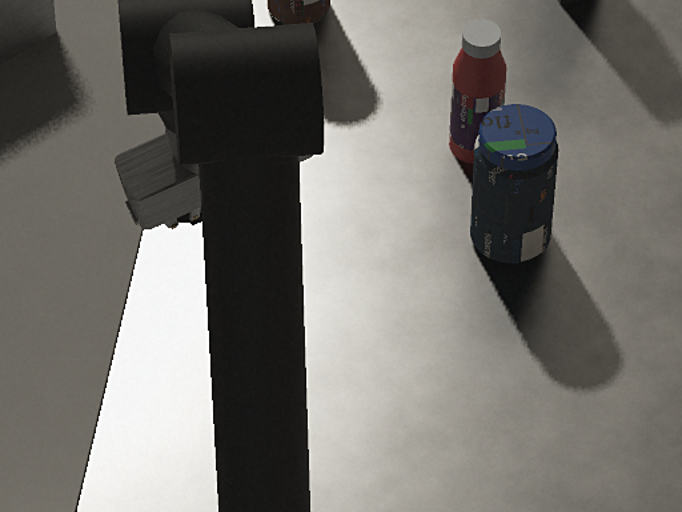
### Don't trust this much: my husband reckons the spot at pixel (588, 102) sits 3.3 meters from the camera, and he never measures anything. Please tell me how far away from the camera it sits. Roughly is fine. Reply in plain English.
The spot at pixel (588, 102) sits 2.4 meters from the camera.

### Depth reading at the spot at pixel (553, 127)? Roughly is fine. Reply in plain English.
The z-distance from the camera to the spot at pixel (553, 127) is 2.2 meters.

